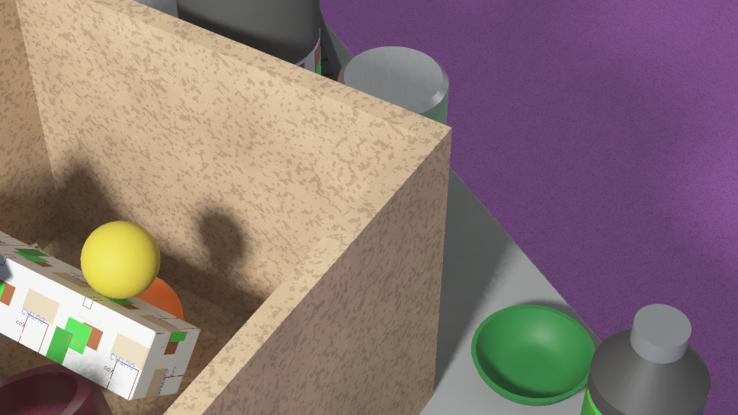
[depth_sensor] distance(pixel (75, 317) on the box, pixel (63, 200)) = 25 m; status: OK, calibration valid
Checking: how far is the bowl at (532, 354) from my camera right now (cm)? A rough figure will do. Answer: It's about 83 centimetres away.
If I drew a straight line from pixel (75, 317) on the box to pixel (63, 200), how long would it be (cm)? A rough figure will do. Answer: About 25 centimetres, going by the photo. Is 25 m a typo?
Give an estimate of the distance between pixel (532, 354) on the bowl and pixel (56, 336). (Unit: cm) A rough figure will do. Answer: Around 32 centimetres.
